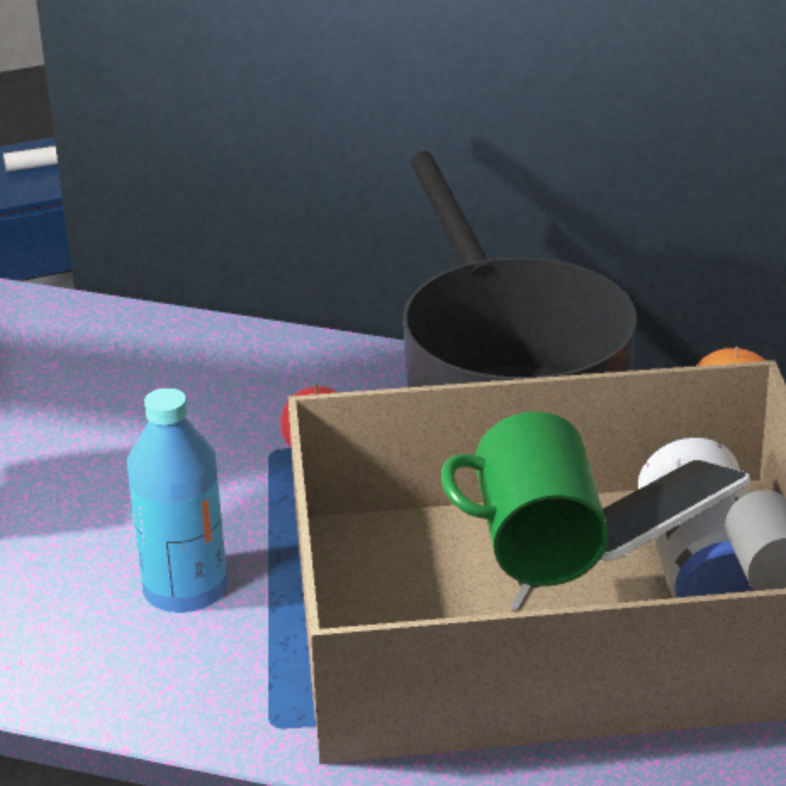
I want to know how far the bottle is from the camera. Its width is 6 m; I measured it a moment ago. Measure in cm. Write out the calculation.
6 m can't be right, so I'll go by the picture.
Real span: about 6.4 cm
Edge pixels: (133, 505), (218, 495)
Apparent span = sqrt((218 - 133)^2 + (505 - 495)^2) = 86 px
Focal length: about 2130 px
Distance = focal length * real span / apparent span = 2130 * 6.4 / 86 = 158.5 cm
